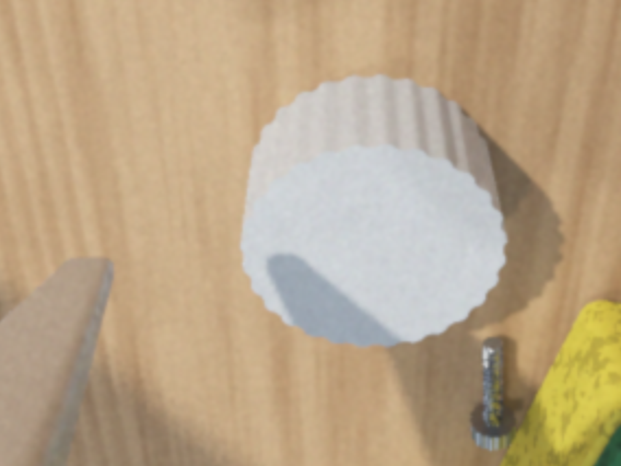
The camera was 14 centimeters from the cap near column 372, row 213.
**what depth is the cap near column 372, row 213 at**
14 centimeters

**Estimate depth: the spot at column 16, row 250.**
Around 17 centimeters

